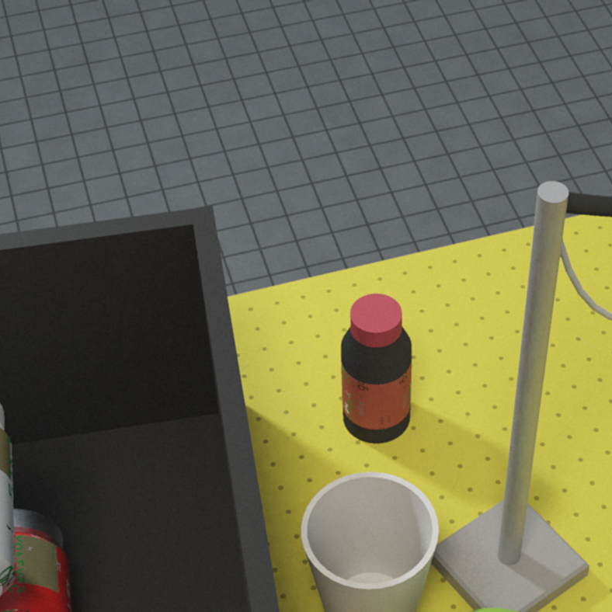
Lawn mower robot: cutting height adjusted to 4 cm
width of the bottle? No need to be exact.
I'd put it at 4 cm.
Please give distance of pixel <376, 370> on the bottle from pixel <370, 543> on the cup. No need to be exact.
Looks like 10 cm.
